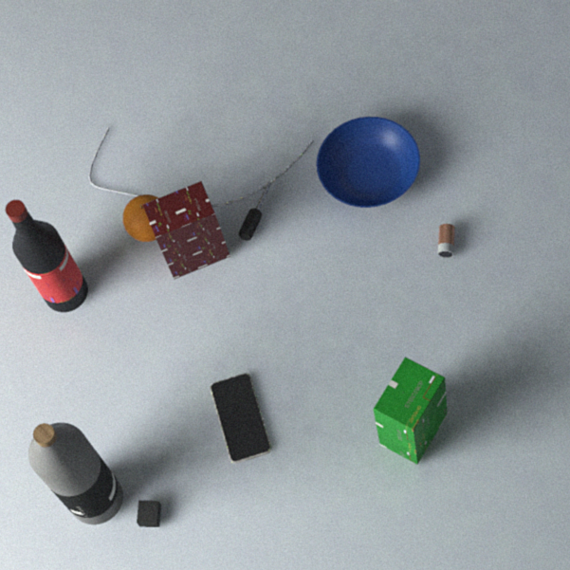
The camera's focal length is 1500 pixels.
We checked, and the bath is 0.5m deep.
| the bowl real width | 0.17m |
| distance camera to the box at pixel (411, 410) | 2.18m |
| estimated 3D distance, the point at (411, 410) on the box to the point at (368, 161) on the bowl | 0.54m |
